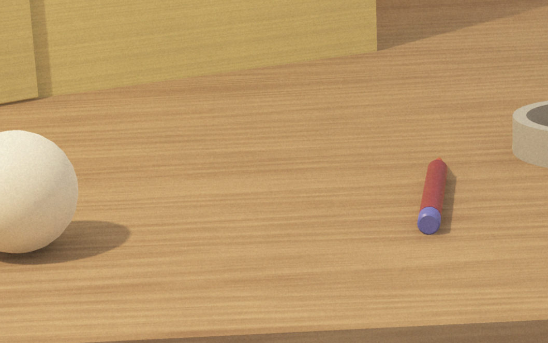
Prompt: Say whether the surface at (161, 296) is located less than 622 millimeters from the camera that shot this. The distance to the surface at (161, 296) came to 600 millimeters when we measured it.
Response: Yes.

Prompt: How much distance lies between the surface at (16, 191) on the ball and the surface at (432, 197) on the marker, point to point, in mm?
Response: 210

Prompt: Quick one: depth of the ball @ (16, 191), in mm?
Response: 630

